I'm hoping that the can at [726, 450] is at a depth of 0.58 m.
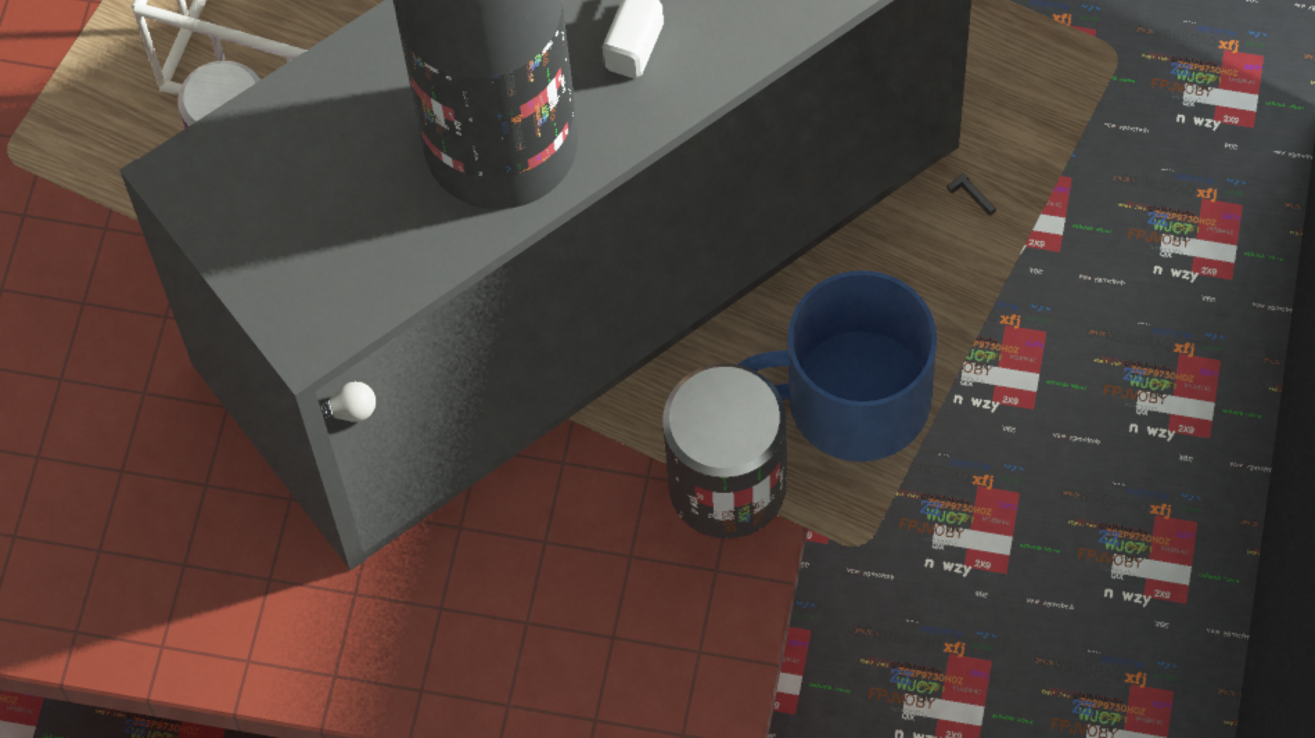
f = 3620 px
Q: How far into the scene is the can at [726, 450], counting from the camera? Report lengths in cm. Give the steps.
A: Physical size ≈ 7.2 cm
Endpoints: (665, 450), (786, 450)
Apparent size = 786 - 665 = 121 px
Depth = focal length · physical size / apparent size = 3620 · 7.2 / 121 = 215.4 cm
